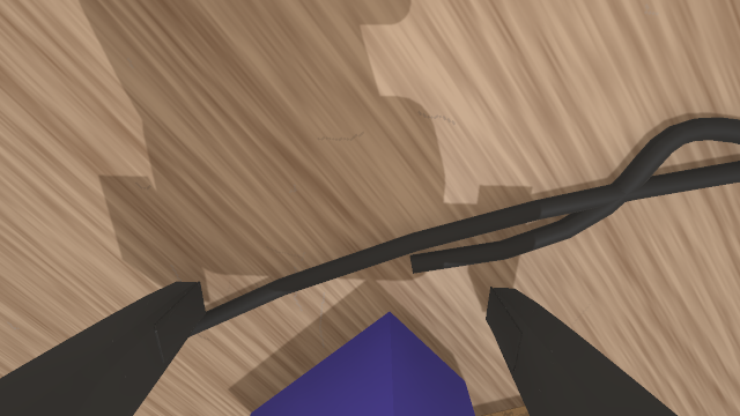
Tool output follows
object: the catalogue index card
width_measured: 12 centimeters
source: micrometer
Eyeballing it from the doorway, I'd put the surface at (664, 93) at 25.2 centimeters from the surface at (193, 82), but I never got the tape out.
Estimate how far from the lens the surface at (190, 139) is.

9.7 centimeters.

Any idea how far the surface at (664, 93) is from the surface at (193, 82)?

13.8 centimeters.

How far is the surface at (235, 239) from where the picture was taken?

10.9 centimeters.

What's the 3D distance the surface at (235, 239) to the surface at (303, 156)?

4 centimeters.

